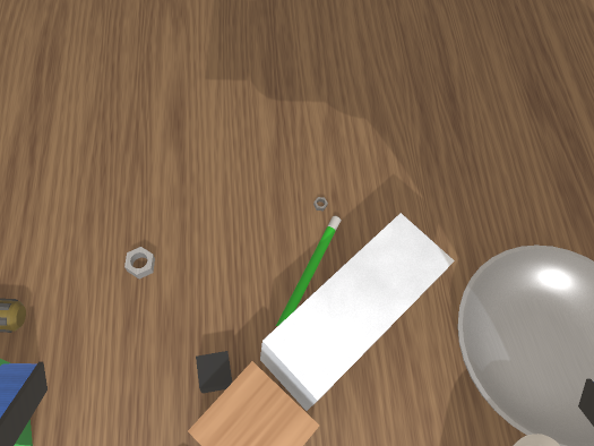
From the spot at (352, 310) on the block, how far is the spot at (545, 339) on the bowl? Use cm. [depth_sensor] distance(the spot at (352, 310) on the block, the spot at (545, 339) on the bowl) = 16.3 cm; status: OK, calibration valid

16.3

